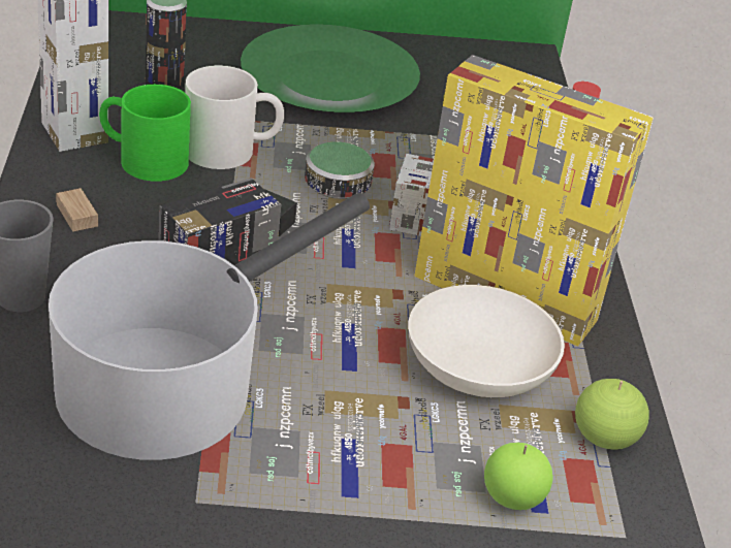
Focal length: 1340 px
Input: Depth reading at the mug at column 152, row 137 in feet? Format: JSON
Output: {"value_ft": 5.3}
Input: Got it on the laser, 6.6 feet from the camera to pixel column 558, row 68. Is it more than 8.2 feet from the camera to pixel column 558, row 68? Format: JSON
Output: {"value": false}
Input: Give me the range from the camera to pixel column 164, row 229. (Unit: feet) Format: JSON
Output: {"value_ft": 4.9}
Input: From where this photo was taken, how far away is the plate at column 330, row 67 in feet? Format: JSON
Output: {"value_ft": 6.3}
